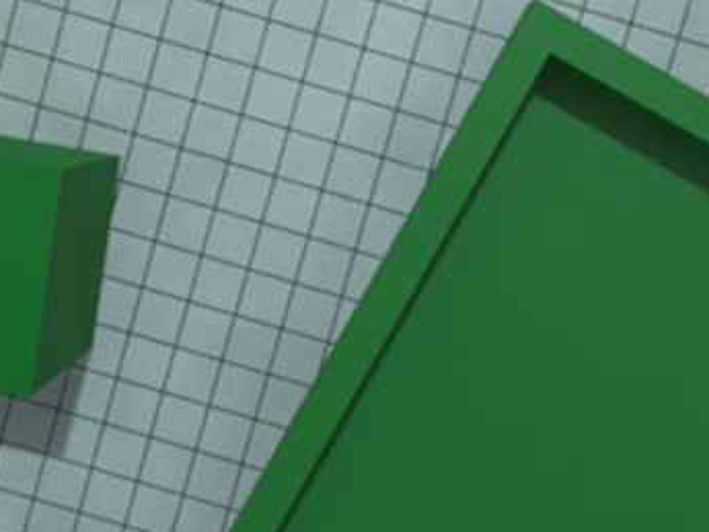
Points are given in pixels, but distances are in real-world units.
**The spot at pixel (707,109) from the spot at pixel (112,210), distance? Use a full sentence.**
Measured point to point, the spot at pixel (707,109) and the spot at pixel (112,210) are 11.2 centimetres apart.

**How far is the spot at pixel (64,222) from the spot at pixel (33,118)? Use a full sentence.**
Going straight from the spot at pixel (64,222) to the spot at pixel (33,118) covers 3.9 centimetres.

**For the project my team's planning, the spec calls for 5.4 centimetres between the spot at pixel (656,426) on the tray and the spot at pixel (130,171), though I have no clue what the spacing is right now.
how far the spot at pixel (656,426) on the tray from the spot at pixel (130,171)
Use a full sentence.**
The vector from the spot at pixel (656,426) on the tray to the spot at pixel (130,171) has a length of 11.1 centimetres.

